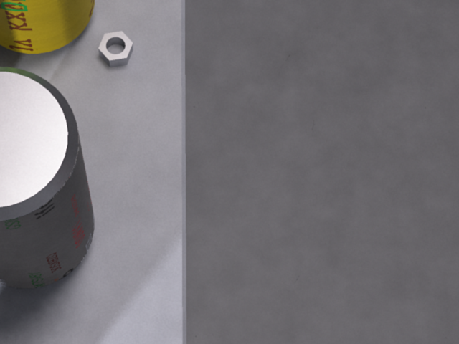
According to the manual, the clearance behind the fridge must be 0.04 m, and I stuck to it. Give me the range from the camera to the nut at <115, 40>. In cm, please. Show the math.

True size ≈ 1.8 cm
Edge pixels: (99, 51), (132, 46)
Apparent size = √((132 − 99)² + (51 − 46)²) = 33 px
Focal length ≈ 1050 px
Distance = focal length × true size / apparent size = 1050 × 1.8 / 33 = 57.3 cm
